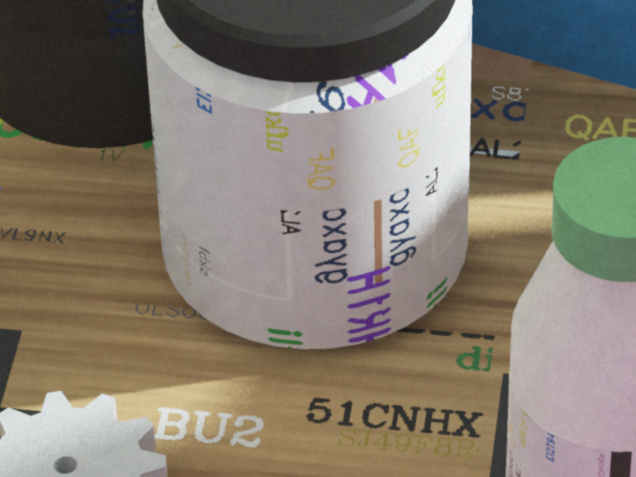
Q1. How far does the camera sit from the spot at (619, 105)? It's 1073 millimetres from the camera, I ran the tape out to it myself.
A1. 1073 millimetres

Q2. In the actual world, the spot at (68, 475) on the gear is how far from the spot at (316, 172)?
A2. around 118 millimetres

